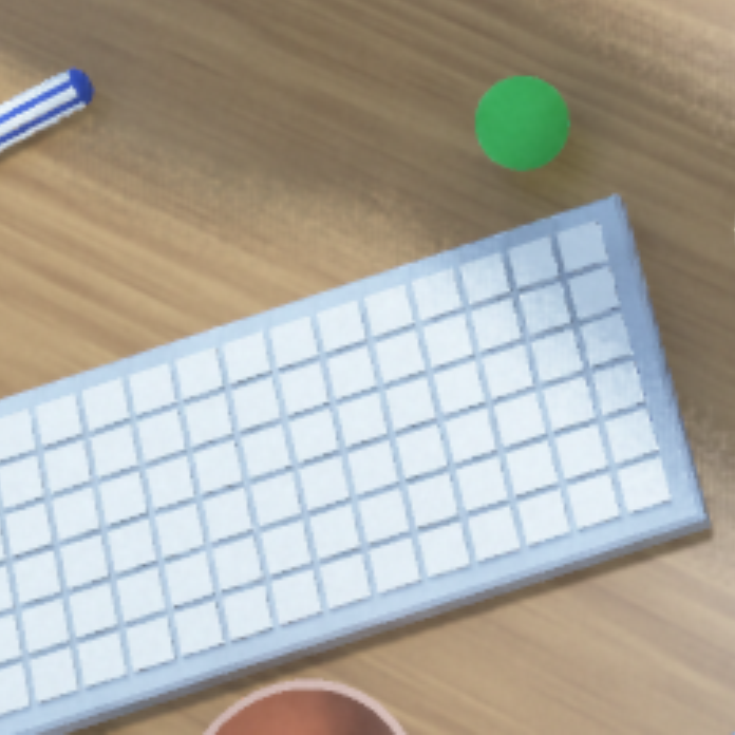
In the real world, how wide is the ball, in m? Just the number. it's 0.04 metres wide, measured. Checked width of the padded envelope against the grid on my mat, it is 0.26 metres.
0.04
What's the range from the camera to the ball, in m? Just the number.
1.53
